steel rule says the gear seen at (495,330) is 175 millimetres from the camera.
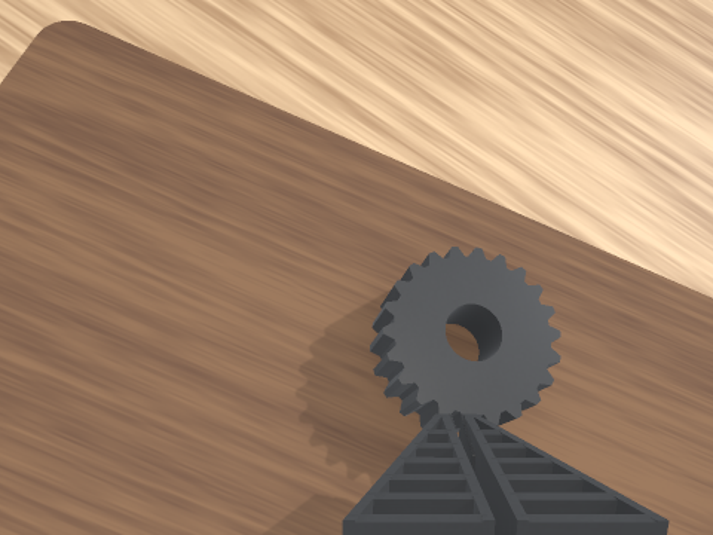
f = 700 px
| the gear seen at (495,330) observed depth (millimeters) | 175 |
